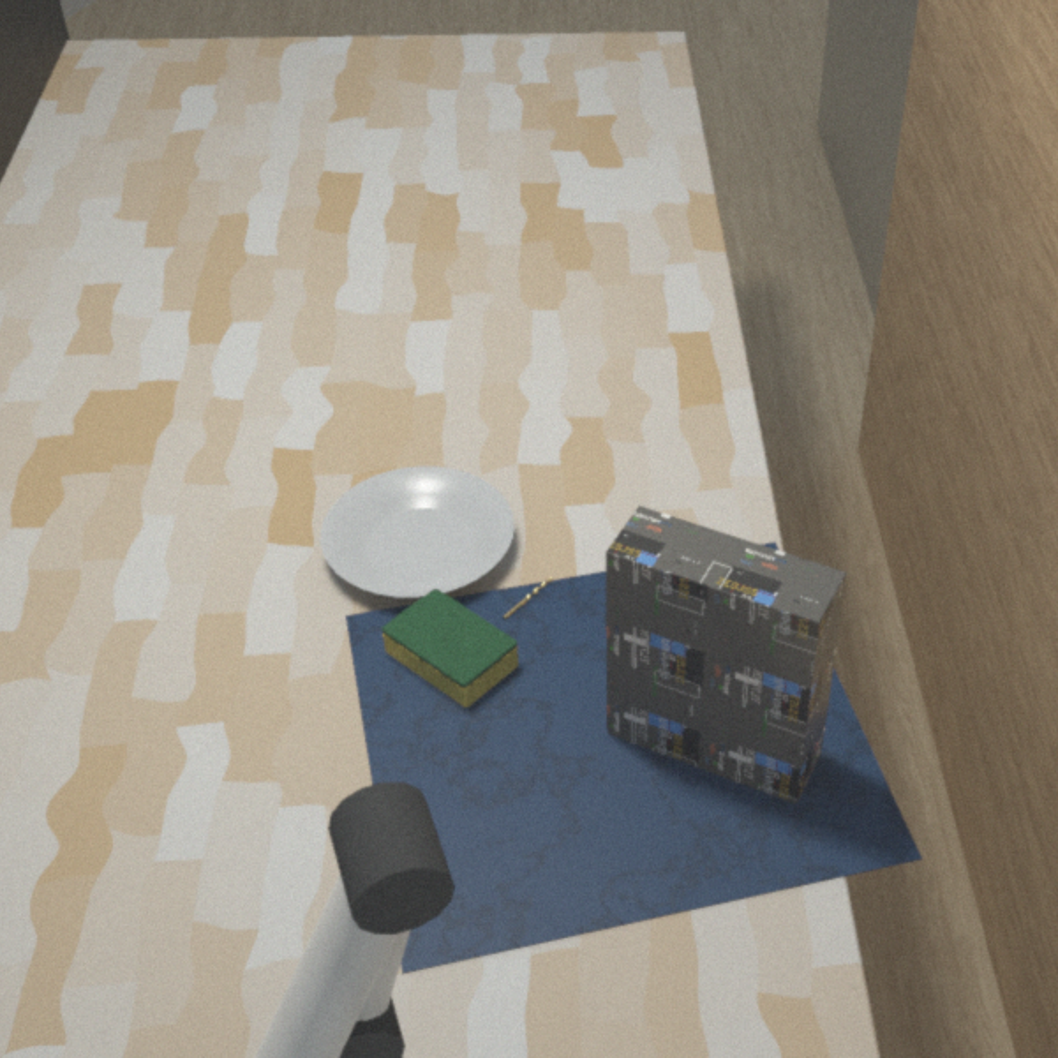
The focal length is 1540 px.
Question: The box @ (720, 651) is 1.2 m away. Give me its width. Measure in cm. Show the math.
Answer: Distance from the camera ≈ 120.0 cm, as given
Opposite edges: (606, 618), (829, 690)
Apparent size = √((829 − 606)² + (690 − 618)²) = 234 px
Actual size = distance from the camera × apparent size / focal length = 120.0 × 234 / 1540 = 18.2 cm
